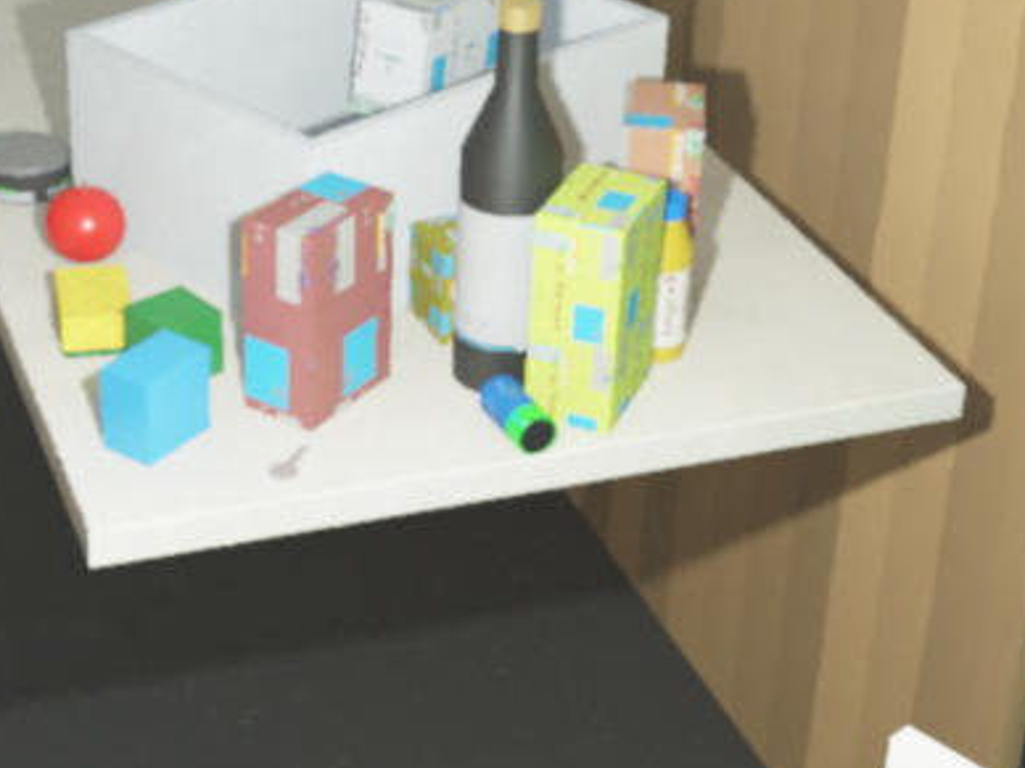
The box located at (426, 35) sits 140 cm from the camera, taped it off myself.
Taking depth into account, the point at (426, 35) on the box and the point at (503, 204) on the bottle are 20 cm apart.
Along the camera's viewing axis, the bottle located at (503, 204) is 123 cm out.
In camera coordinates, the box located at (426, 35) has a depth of 140 cm.
